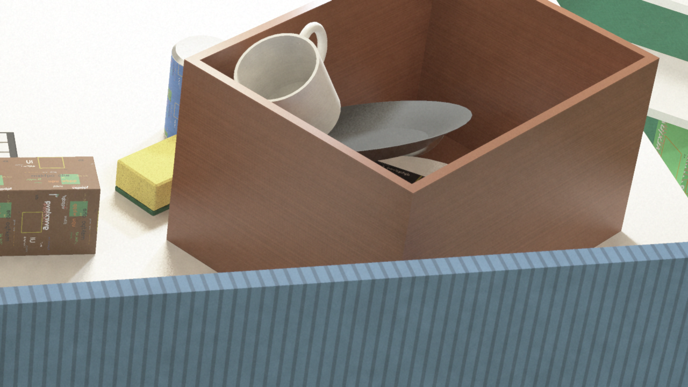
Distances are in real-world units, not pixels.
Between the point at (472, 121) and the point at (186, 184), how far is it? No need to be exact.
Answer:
0.4 meters
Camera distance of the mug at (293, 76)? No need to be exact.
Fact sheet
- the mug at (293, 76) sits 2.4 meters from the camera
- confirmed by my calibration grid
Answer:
2.4 meters
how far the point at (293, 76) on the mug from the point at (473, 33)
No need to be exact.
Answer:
0.3 meters
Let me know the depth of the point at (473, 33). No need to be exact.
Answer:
2.6 meters
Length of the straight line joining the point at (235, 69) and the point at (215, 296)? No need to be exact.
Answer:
0.7 meters
